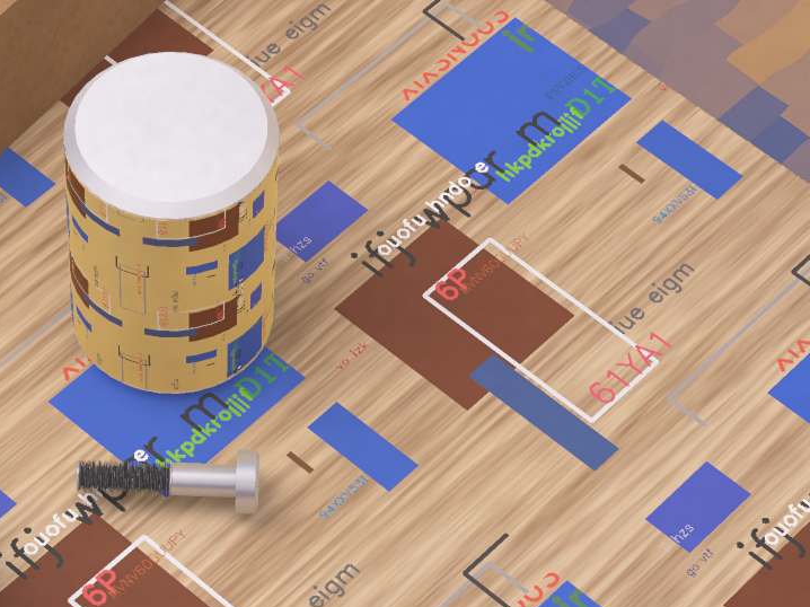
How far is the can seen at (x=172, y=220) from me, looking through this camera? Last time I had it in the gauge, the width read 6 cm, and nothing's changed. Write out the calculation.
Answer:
Physical size = 6.0 cm, as given
Endpoints: (68, 222), (275, 222)
Size in the image = 275 - 68 = 207 px
Focal length: about 3420 px
Distance from the camera = focal length * physical size / size in the image = 3420 * 6.0 / 207 = 99.1 cm
